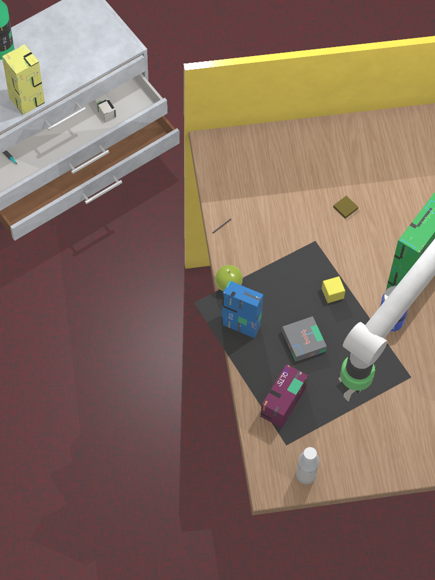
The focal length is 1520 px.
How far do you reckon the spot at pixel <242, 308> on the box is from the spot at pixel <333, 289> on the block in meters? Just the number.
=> 0.27
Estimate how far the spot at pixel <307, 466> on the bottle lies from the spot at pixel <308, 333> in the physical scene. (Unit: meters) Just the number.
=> 0.39
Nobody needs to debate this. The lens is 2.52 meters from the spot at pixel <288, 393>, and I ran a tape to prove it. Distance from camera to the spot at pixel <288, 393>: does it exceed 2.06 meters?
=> Yes
